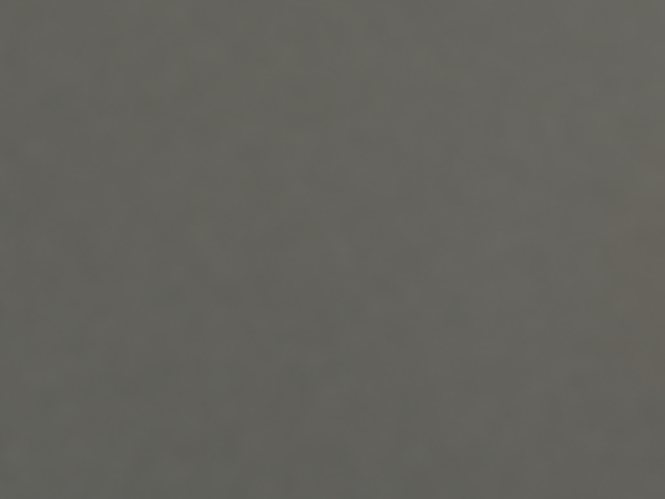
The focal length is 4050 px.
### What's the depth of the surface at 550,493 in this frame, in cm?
Close to 96.1cm.

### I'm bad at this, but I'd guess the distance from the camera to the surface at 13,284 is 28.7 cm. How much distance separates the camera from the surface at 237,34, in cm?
Roughly 82.8cm.

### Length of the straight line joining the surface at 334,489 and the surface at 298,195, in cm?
Roughly 10.2cm.

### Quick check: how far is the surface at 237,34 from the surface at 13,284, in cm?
My estimate is 8.1cm.

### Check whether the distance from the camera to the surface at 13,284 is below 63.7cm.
No.

